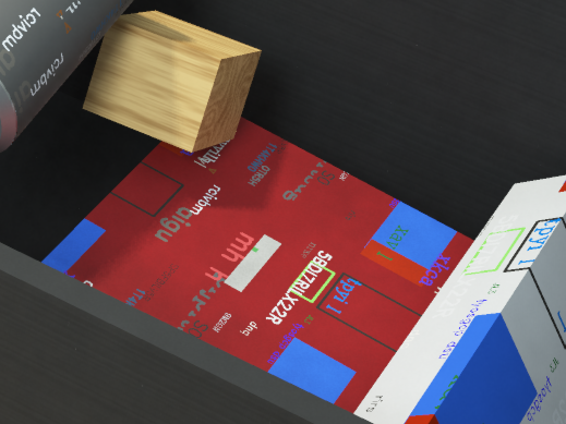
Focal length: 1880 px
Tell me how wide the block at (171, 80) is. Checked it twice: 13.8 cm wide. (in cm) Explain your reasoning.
Actual span ≈ 13.8 cm (from the question)
No estimate is needed, so the answer is 13.8 cm.
